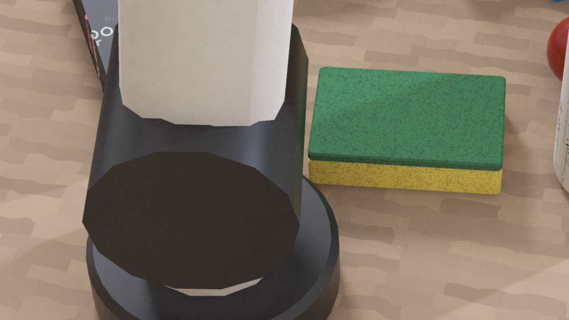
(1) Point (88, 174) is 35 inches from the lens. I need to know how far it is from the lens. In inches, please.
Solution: 35 inches.
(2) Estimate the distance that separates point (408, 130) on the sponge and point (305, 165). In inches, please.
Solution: 2.4 inches.
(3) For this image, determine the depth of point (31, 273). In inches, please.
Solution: 33.2 inches.
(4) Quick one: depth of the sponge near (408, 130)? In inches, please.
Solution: 34.1 inches.
